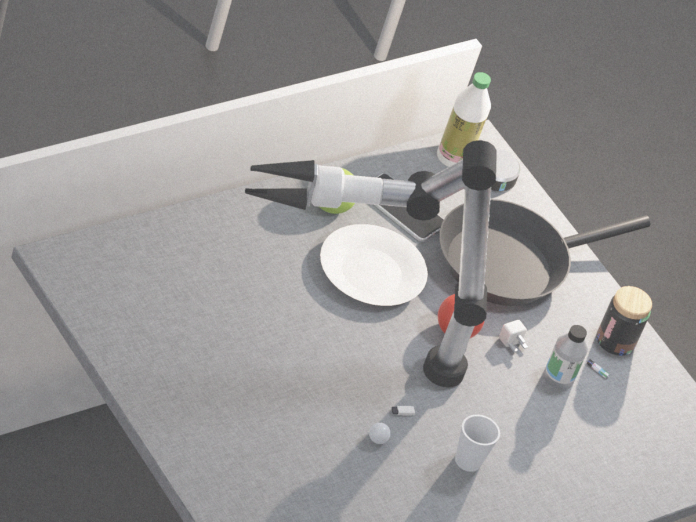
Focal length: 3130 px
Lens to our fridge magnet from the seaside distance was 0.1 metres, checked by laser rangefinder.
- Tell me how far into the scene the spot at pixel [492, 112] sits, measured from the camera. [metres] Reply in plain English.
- The spot at pixel [492, 112] sits 6.8 metres from the camera.
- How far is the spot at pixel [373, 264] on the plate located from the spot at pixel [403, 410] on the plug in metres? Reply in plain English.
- Taking depth into account, the spot at pixel [373, 264] on the plate and the spot at pixel [403, 410] on the plug are 0.3 metres apart.
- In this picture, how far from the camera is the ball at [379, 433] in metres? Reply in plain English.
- Along the camera's viewing axis, the ball at [379, 433] is 5.2 metres out.
